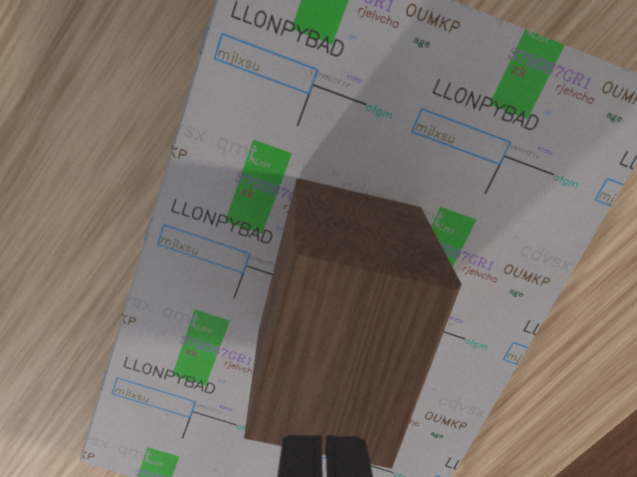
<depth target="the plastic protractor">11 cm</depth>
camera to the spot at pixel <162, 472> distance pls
I'd say 26.8 cm.
